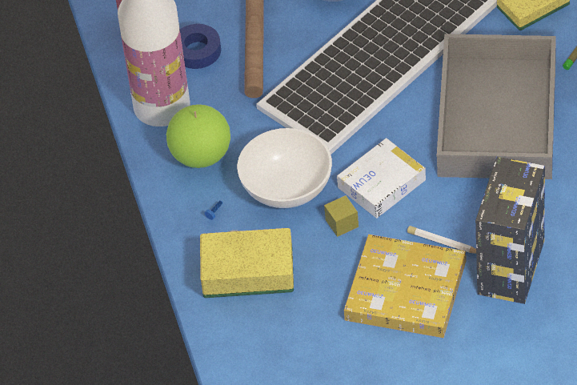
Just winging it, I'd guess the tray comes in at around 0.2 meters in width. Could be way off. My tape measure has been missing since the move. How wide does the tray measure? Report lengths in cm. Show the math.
Depth ≈ 372.4 cm
Opposite edges: (440, 104), (554, 108)
Apparent size = √((554 - 440)² + (108 - 104)²) = 114 px
Focal length ≈ 2780 px
Actual size = depth · apparent size / focal length = 372.4 · 114 / 2780 = 15.3 cm
